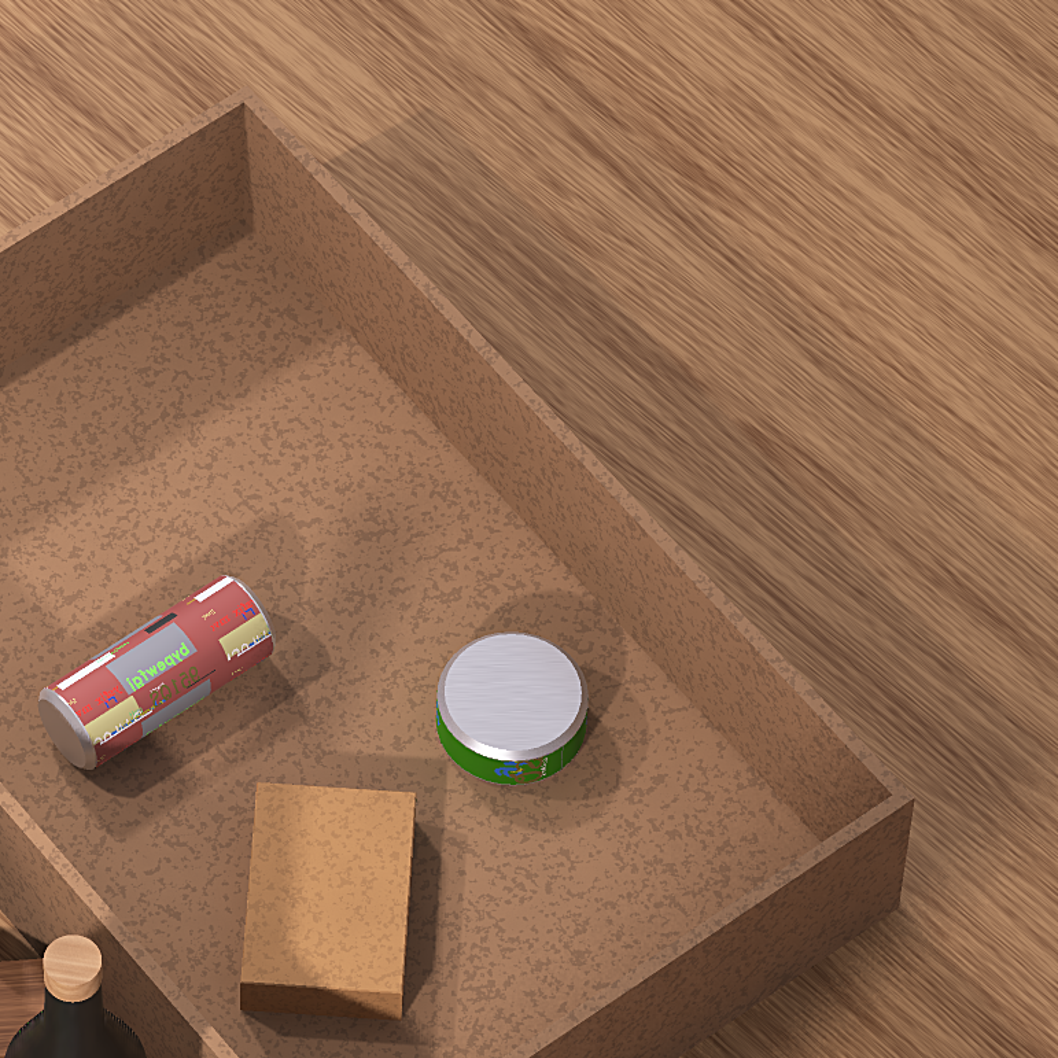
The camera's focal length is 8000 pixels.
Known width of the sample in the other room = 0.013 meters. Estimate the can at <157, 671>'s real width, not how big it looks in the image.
0.05 meters
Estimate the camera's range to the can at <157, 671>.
4.48 meters
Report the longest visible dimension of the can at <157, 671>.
0.14 meters
